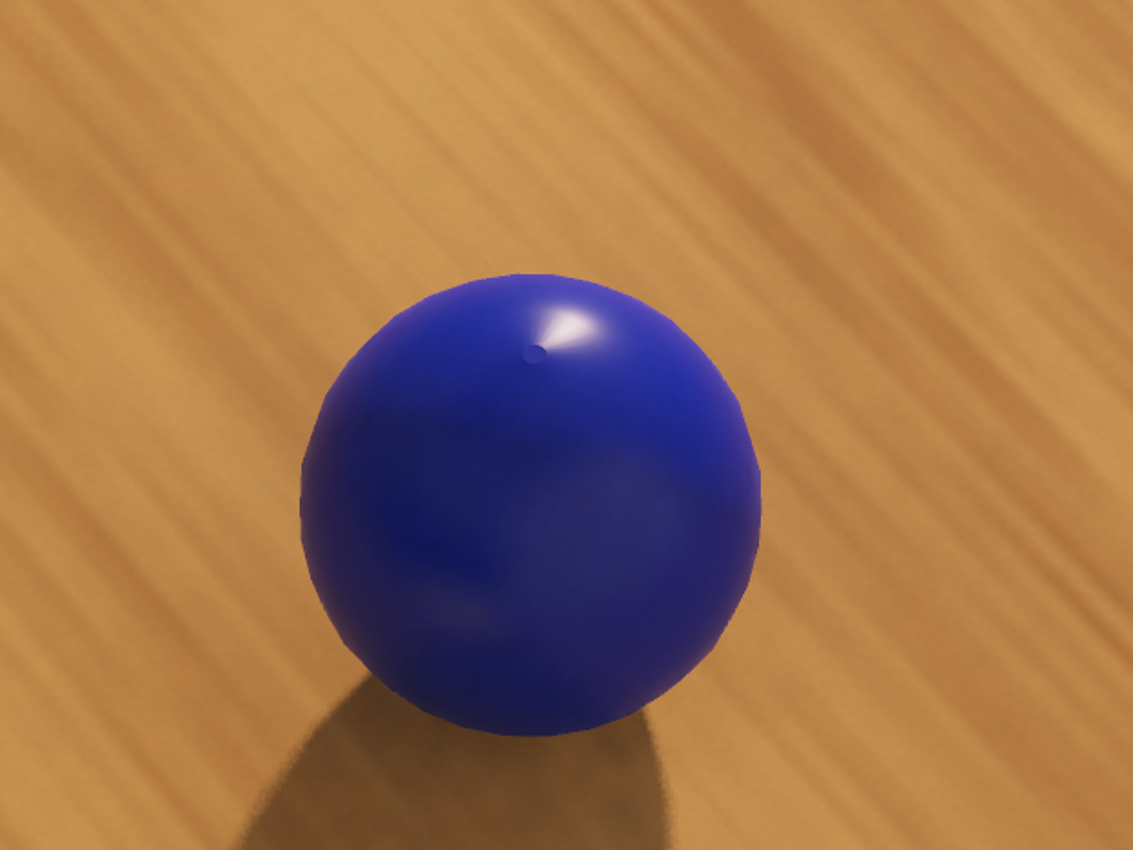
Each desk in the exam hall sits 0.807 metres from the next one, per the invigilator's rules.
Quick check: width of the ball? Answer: 0.039 metres
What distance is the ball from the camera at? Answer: 0.475 metres
